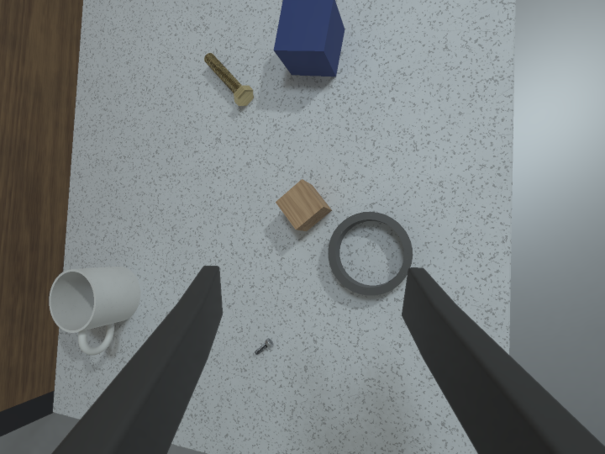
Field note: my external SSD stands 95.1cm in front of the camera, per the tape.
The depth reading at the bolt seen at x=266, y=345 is 43.7cm.
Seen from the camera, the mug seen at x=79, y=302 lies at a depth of 50.7cm.
